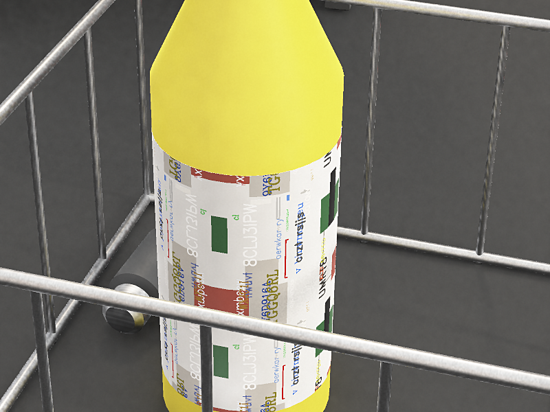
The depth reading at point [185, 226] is 17.4 inches.
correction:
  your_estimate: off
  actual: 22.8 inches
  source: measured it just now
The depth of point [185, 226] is 22.8 inches.
